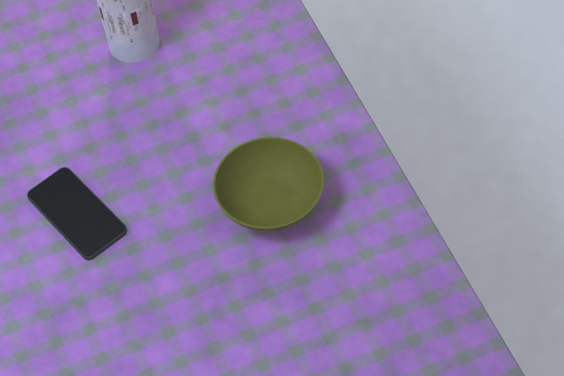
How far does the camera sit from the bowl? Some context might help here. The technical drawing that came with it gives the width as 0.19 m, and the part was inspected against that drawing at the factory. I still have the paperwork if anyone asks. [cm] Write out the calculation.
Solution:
Physical size ≈ 19.0 cm (from the question)
Endpoints: (221, 160), (314, 206)
Size in pixels = √((314 − 221)² + (206 − 160)²) = 104 px
Focal length ≈ 1350 px
Distance from the camera = focal length × physical size ÷ size in pixels = 1350 × 19.0 ÷ 104 = 246.6 cm
